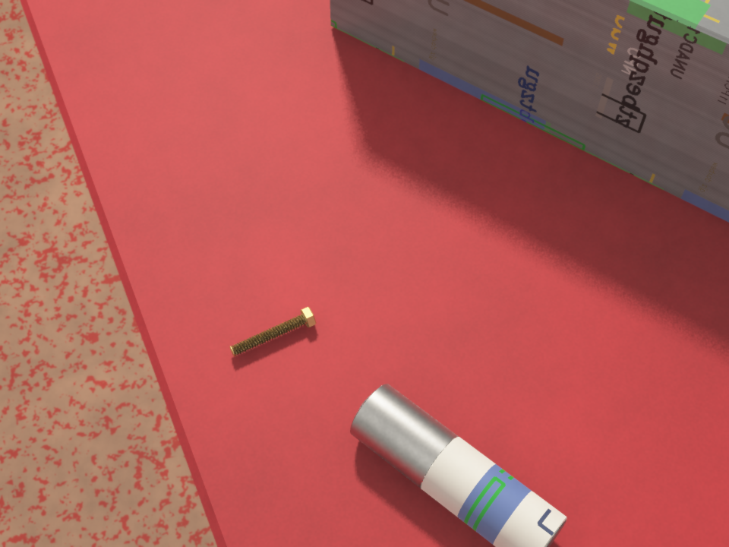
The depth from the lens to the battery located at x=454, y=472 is 21.2 cm.
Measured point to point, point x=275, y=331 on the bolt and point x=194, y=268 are 3 cm apart.
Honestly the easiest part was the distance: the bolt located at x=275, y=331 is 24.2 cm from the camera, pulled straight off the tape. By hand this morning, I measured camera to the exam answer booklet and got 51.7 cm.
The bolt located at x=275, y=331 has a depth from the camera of 24.2 cm.
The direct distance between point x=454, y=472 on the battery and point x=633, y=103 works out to 10.7 cm.
